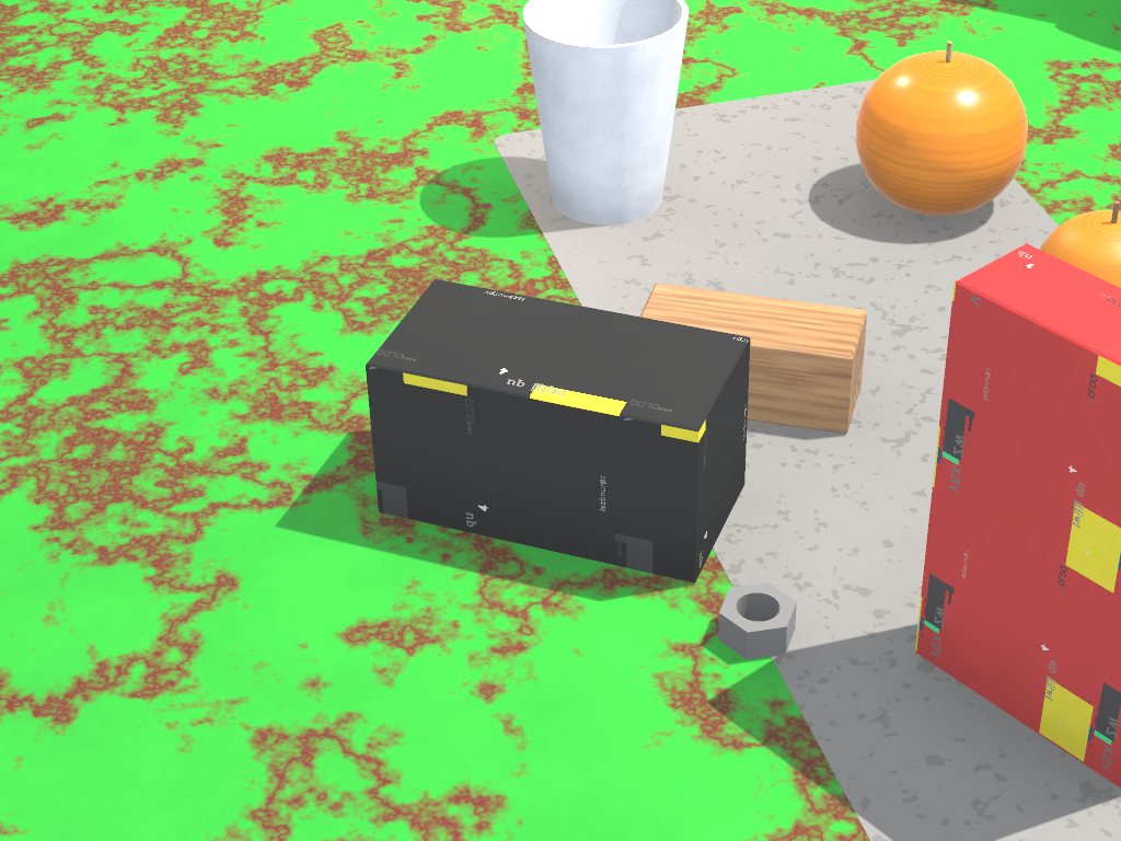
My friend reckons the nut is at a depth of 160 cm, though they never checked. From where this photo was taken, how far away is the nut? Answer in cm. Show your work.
True span ≈ 2.8 cm
Edges: (719, 620), (795, 620)
Span in the image = 795 - 719 = 76 px
Focal length ≈ 2050 px
Distance from the camera = focal length * true span / span in the image = 2050 * 2.8 / 76 = 75.5 cm
